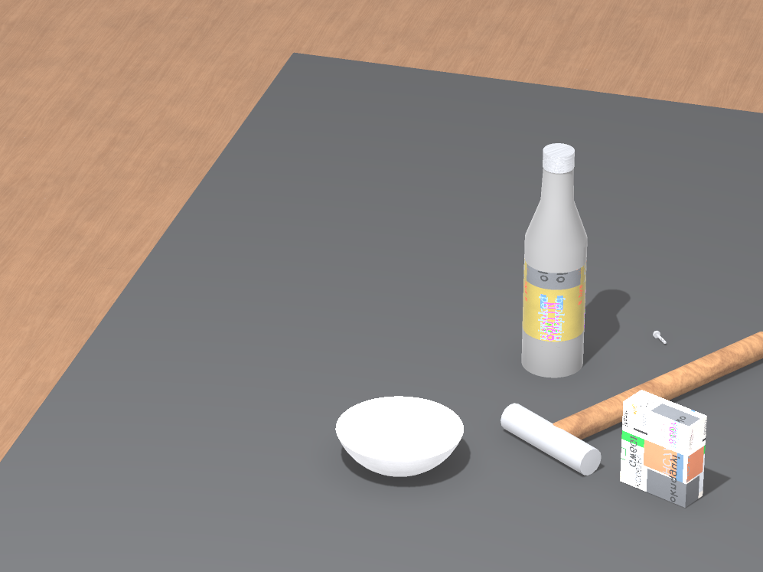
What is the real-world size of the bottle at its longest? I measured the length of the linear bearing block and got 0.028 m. 0.24 m
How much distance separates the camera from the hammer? 3.74 m
